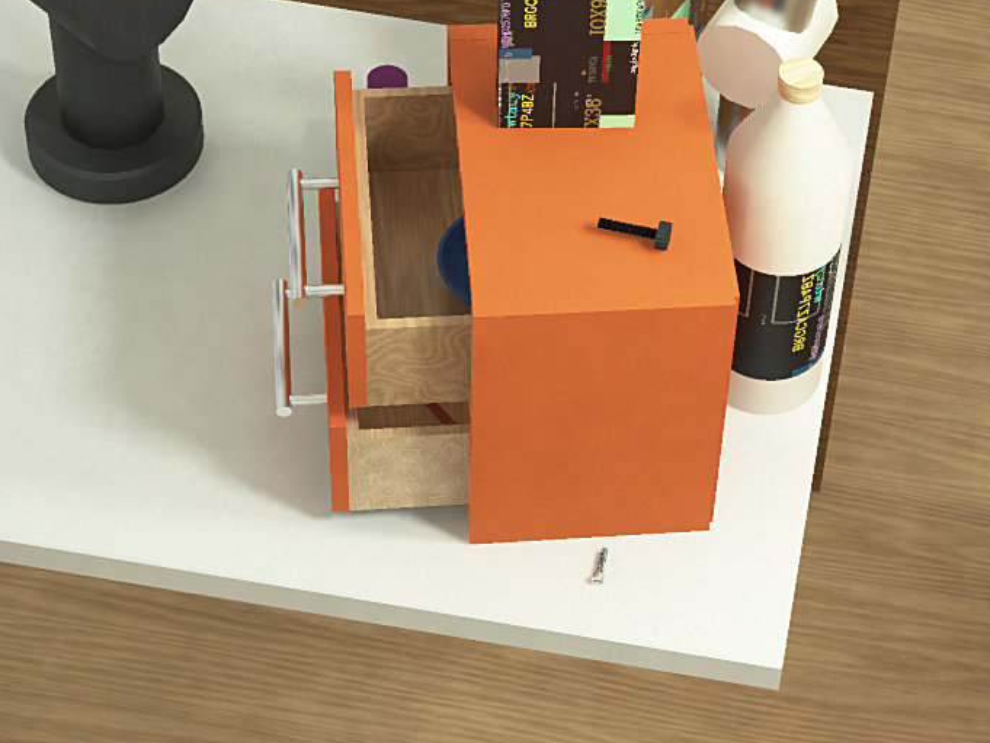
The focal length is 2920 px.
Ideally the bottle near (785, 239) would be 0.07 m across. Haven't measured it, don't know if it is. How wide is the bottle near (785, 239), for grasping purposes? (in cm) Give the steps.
Depth ≈ 202.4 cm
Endpoints: (728, 230), (841, 242)
Span in pixels = √((841 - 728)² + (242 - 230)²) = 114 px
True span = depth × span in pixels / focal length = 202.4 × 114 / 2920 = 7.9 cm
